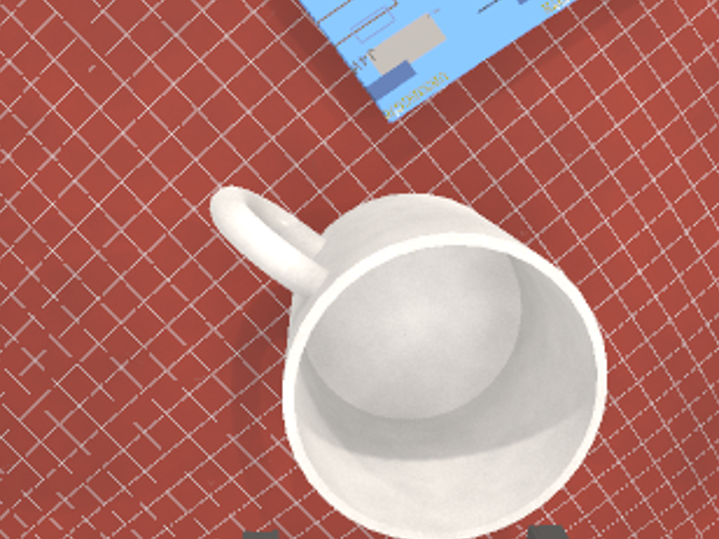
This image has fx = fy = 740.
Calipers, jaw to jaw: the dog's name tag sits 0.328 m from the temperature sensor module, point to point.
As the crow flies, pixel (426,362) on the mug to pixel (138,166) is 0.125 m.
